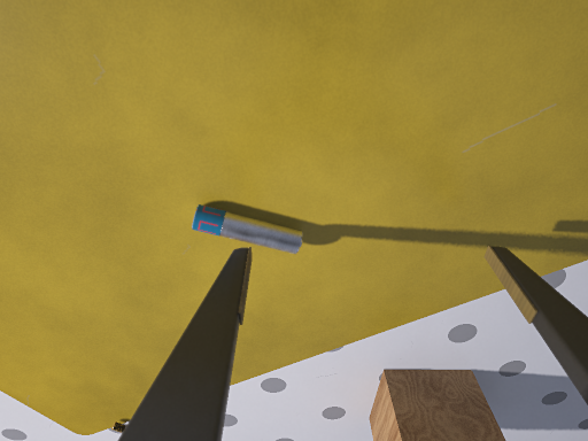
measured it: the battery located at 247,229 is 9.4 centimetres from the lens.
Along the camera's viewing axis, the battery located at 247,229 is 9.4 centimetres out.
